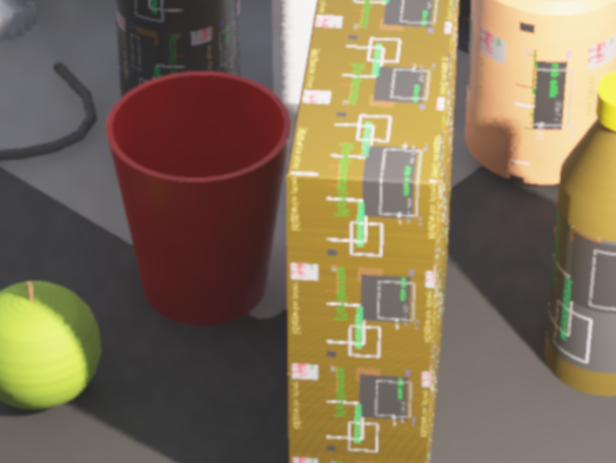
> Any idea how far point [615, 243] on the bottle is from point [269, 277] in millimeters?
206 mm
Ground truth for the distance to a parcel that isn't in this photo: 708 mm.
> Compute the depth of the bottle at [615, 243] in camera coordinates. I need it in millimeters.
1125 mm
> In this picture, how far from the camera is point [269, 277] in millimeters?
1254 mm
